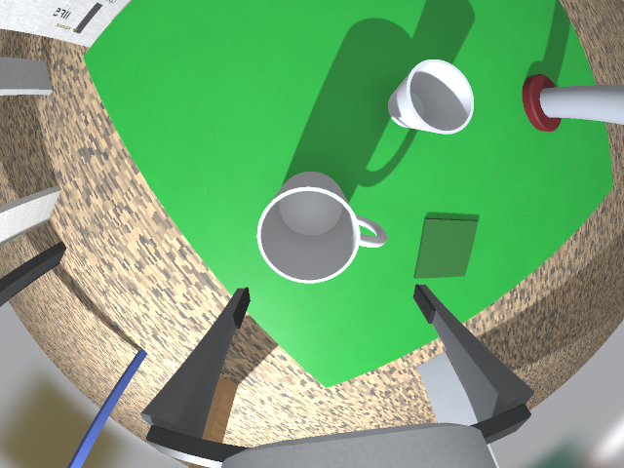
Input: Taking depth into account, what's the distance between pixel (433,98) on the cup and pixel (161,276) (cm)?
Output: Approximately 139.4 cm.
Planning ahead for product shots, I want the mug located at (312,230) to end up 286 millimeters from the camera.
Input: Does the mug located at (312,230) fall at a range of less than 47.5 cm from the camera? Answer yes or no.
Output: Yes.
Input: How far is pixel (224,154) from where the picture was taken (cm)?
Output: Approximately 27.3 cm.
